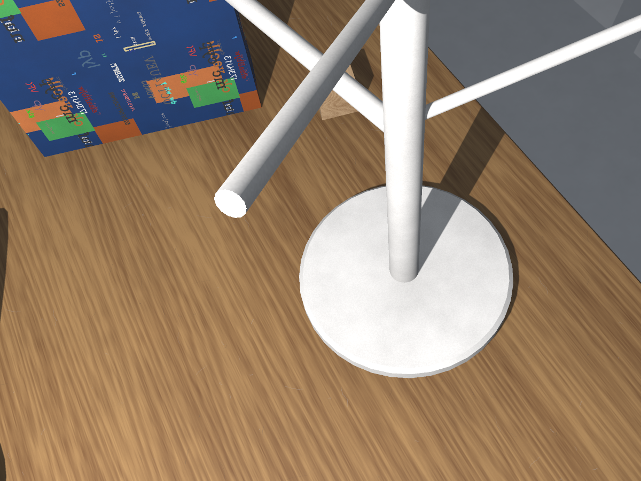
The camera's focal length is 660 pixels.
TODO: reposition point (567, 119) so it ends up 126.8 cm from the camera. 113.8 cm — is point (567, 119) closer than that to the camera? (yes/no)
No.
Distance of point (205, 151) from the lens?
54.4 cm.
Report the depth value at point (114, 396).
44.7 cm.
